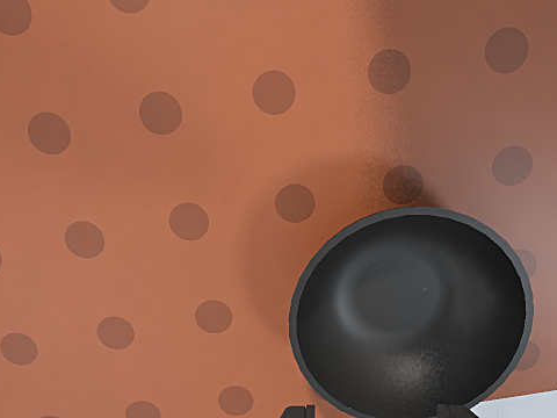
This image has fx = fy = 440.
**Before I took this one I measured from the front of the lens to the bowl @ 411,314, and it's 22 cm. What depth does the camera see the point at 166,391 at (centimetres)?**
That's 24.5 cm.

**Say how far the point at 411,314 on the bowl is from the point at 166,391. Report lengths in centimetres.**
13.8 cm

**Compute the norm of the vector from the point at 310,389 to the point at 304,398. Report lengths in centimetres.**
I get 0.7 cm.

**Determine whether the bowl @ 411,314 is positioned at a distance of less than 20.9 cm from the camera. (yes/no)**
no

